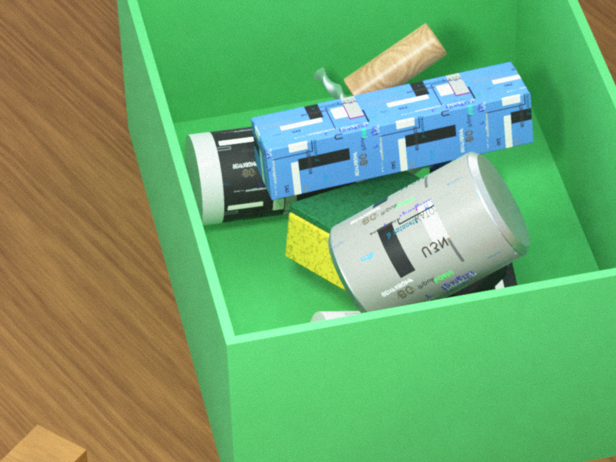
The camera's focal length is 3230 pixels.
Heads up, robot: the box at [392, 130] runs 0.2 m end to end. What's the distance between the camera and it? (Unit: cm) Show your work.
Physical span ≈ 20.0 cm (your figure)
Edge pixels: (256, 160), (530, 100)
Span in pixels = √((530 - 256)² + (160 - 100)²) = 280 px
Distance = focal length × physical span / span in pixels = 3230 × 20.0 / 280 = 230.7 cm
